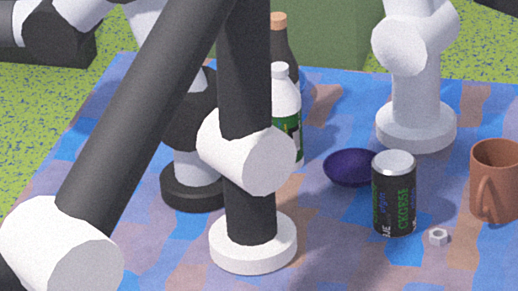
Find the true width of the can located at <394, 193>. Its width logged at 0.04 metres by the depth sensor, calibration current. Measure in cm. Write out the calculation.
True size ~ 4.0 cm (your figure)
So the width is 4.0 cm.
